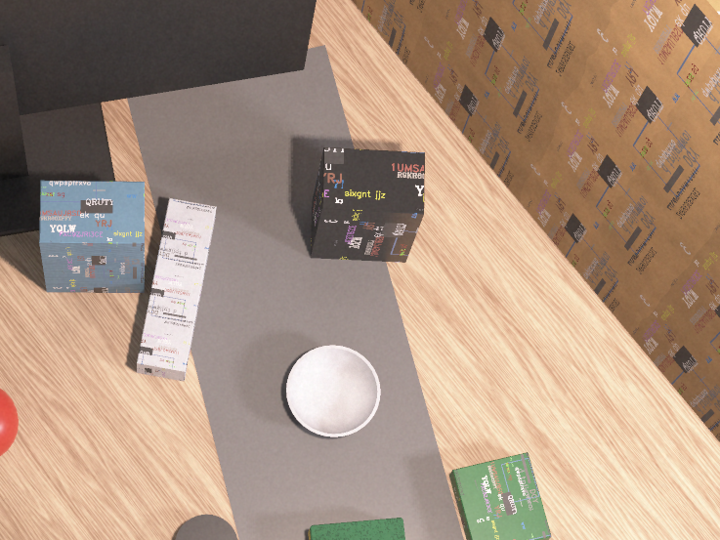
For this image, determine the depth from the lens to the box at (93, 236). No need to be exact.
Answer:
It's roughly 2 metres from the lens.
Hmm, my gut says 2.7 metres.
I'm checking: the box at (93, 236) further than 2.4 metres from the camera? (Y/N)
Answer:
N
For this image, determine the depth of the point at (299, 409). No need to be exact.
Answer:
It's 2.1 metres away.
